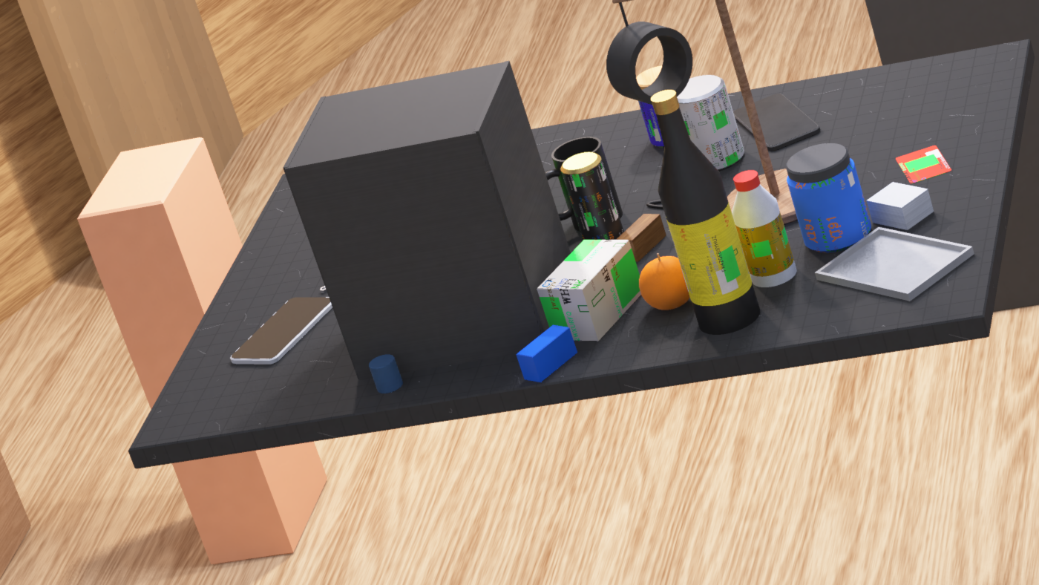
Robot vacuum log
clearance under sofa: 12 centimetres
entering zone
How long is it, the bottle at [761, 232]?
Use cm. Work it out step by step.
Depth ≈ 412.8 cm
Endpoints: (744, 172), (776, 285)
Size in the image = √((776 − 744)² + (285 − 172)²) = 117 px
Focal length ≈ 3430 px
Real size = depth × size in the image / focal length = 412.8 × 117 / 3430 = 14.1 cm
